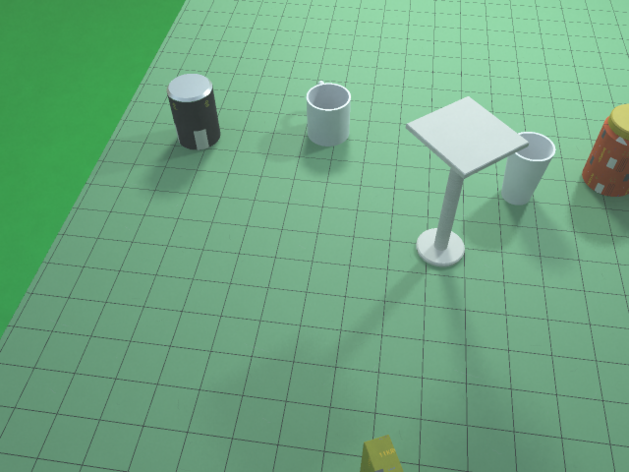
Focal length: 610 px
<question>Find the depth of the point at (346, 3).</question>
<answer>about 1352 millimeters</answer>
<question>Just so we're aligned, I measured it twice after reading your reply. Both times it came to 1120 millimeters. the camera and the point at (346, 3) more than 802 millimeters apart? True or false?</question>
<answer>true</answer>
